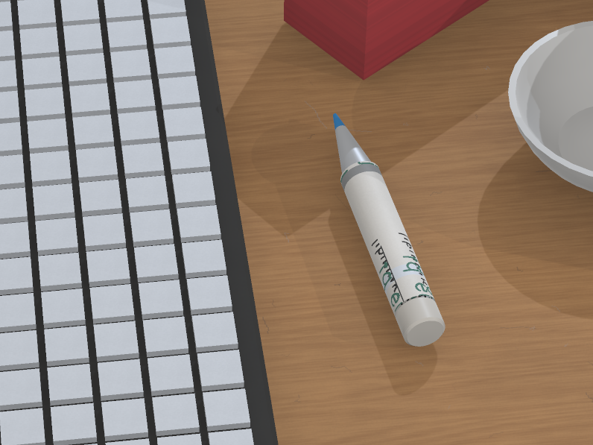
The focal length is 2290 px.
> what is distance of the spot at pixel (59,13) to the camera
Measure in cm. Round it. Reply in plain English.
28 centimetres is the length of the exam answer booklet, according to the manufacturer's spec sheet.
The camera is separated from the spot at pixel (59,13) by 100 centimetres.
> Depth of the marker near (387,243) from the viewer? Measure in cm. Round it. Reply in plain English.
The depth at the marker near (387,243) is 91 centimetres.
